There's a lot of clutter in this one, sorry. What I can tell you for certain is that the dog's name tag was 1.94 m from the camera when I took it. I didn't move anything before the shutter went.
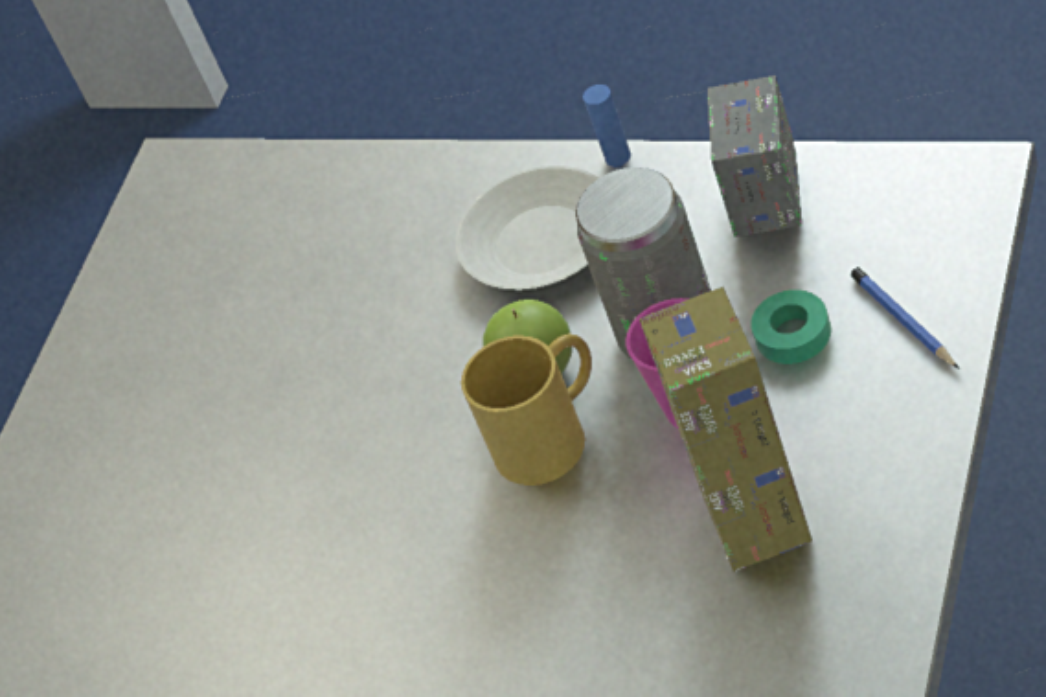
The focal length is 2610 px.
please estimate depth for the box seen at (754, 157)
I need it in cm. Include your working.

Real size ≈ 12.6 cm
Edges: (740, 83), (767, 230)
Size in pixels = √((767 - 740)² + (230 - 83)²) = 149 px
Depth = focal length × real size / size in pixels = 2610 × 12.6 / 149 = 220.7 cm
